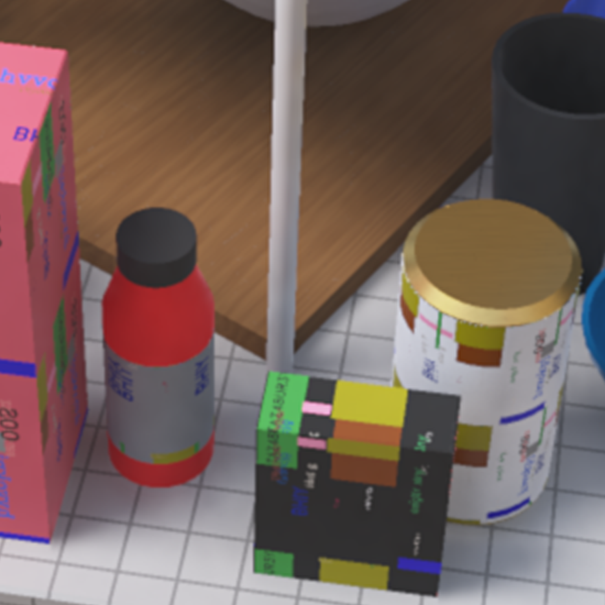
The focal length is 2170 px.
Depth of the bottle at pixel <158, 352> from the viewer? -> 81.6 centimetres.
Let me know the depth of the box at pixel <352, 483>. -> 79.4 centimetres.
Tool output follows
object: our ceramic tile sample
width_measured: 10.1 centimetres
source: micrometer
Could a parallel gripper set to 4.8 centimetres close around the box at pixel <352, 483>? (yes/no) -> No.
